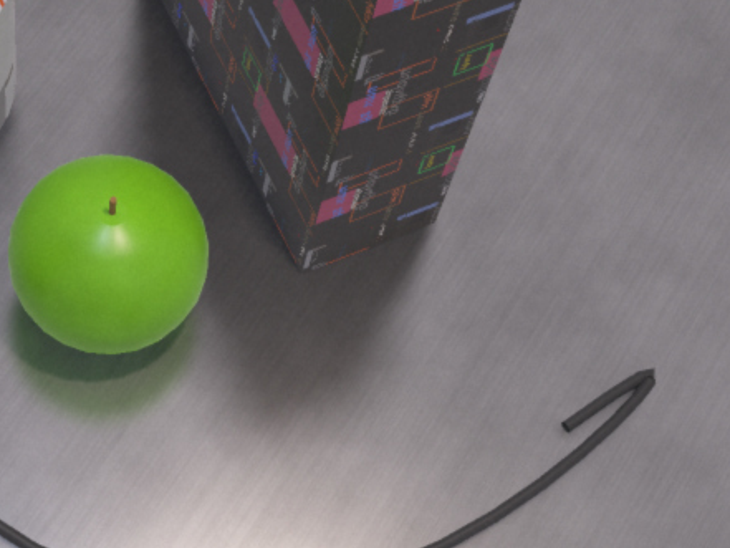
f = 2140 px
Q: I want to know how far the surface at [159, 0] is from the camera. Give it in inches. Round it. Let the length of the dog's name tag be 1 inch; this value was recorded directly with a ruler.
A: 35 inches
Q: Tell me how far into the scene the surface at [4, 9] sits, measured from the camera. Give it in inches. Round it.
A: 31 inches
